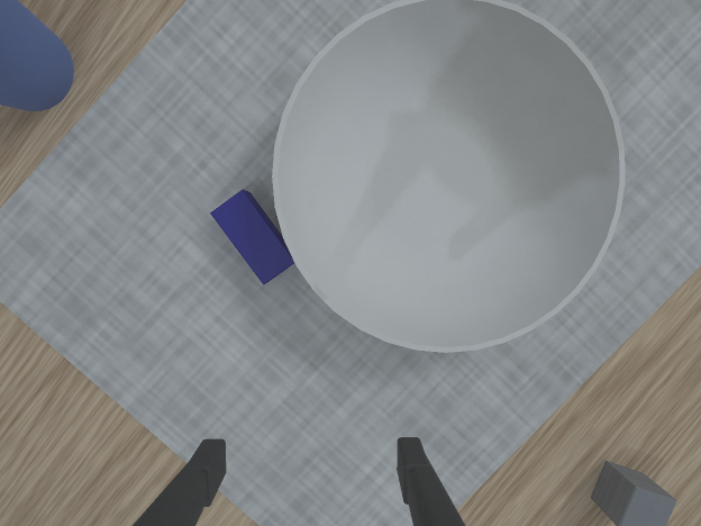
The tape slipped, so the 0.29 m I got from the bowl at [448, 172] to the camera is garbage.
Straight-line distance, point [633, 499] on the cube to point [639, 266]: 0.145 m.
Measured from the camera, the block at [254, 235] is 0.229 m away.
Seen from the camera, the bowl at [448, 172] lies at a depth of 0.243 m.
